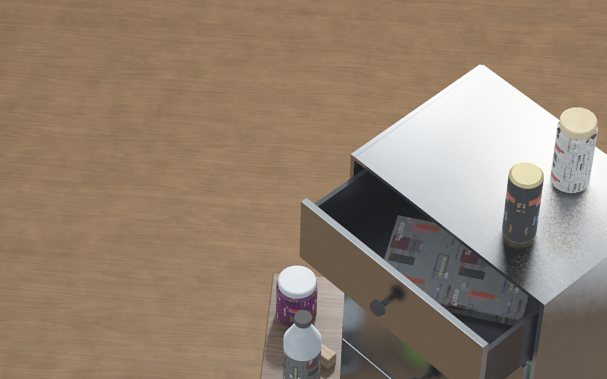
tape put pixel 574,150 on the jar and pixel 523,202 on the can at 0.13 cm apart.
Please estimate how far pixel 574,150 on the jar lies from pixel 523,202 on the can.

That 0.13 cm doesn't fit this picture. I'd estimate 0.13 m.

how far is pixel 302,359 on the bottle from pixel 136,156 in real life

1.72 m

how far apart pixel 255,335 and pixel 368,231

1.55 m

